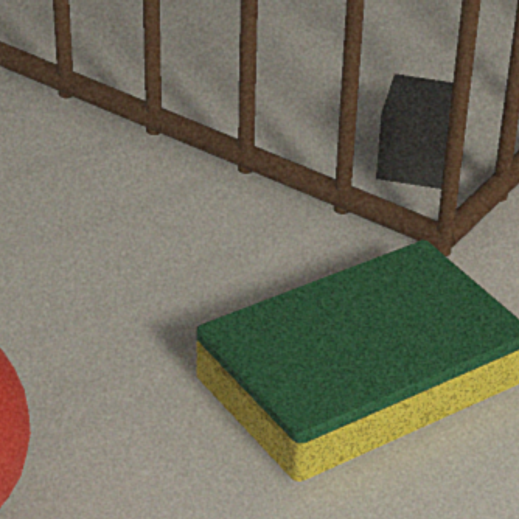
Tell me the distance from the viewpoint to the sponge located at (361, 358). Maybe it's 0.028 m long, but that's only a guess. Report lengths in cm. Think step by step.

True size ≈ 10.9 cm
Edge pixels: (230, 412), (491, 295)
Size in the image = √((491 − 230)² + (412 − 295)²) = 286 px
Focal length ≈ 1710 px
Distance = focal length × true size / size in the image = 1710 × 10.9 / 286 = 65.2 cm
